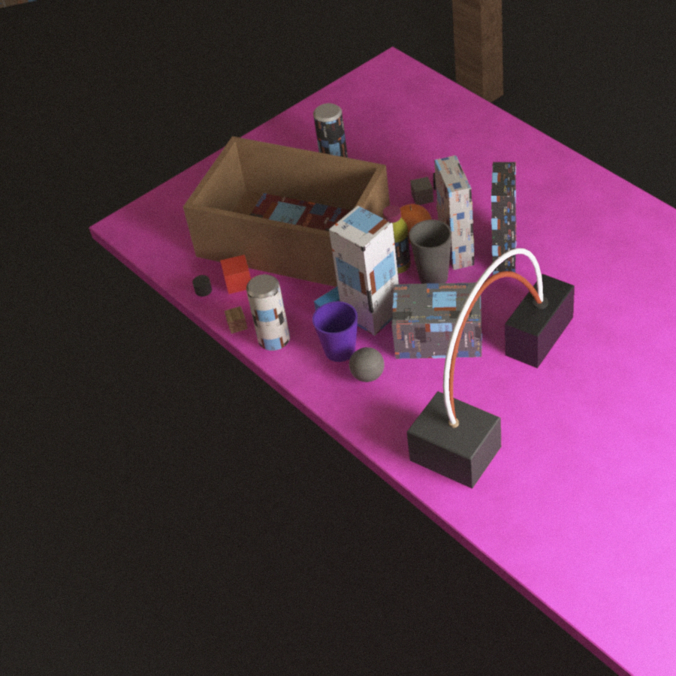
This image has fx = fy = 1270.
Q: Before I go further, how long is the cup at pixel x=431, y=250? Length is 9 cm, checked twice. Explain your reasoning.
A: Physical size = 9.0 cm (as stated)
No estimate is needed, so the answer is 9.0 cm.
